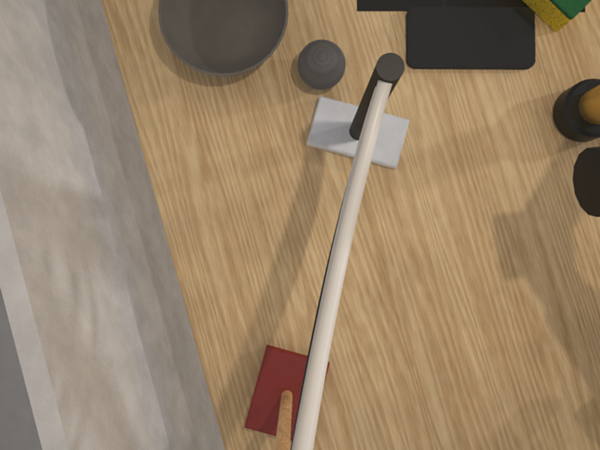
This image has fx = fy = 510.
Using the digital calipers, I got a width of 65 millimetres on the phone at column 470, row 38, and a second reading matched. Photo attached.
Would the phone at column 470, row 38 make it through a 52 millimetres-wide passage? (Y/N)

N

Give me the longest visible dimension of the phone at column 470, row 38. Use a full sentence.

The overall length of the phone at column 470, row 38 works out to 134 millimetres.

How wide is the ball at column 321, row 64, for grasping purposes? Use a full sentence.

Measured across, the ball at column 321, row 64 comes to 46 millimetres.

